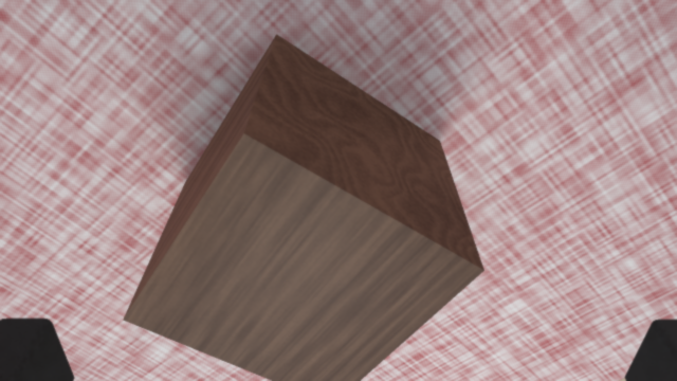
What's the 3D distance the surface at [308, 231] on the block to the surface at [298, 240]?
0.1 in
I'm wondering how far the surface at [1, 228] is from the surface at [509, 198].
6.3 in
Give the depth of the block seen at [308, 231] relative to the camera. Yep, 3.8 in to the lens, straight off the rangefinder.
3.8 in
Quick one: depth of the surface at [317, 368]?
4.7 in
